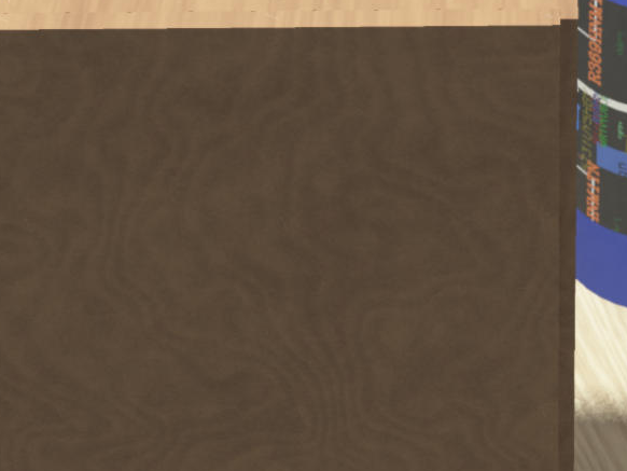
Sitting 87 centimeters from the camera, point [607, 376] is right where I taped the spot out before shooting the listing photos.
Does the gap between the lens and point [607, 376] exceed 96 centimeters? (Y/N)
N.
